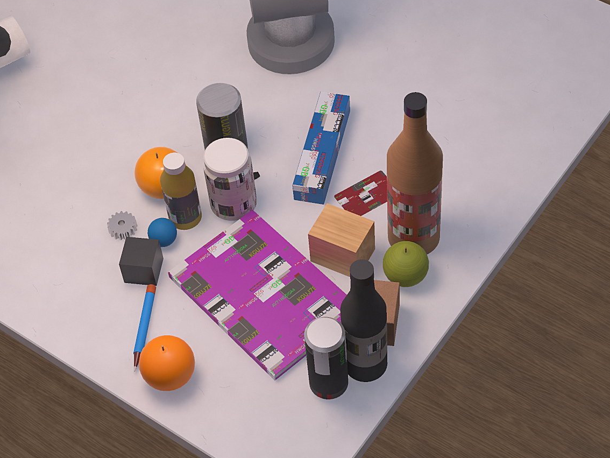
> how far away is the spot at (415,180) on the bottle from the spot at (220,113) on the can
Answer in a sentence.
That's roughly 0.33 meters.
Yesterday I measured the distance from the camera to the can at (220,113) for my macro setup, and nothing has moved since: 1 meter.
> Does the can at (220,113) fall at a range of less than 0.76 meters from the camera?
Nope
